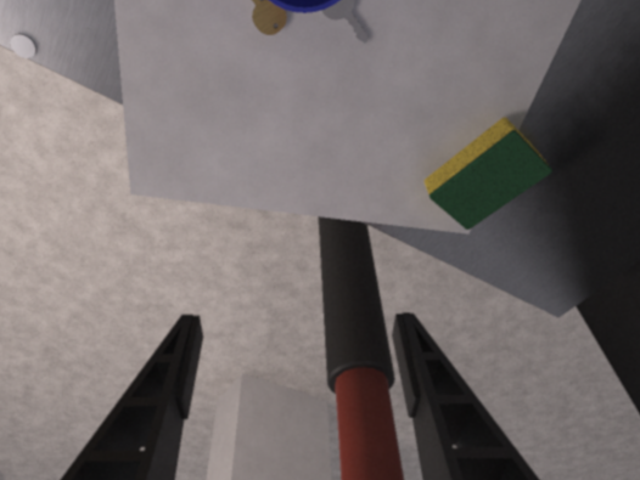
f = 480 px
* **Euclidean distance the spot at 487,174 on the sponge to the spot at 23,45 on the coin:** 39.5 cm
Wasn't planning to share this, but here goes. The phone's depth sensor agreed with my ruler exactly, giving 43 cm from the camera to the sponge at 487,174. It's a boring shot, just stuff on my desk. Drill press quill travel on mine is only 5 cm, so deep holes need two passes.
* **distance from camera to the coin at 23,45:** 36.8 cm
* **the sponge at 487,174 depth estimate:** 43 cm
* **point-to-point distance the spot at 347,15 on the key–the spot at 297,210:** 19.2 cm
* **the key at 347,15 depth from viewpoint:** 36.3 cm
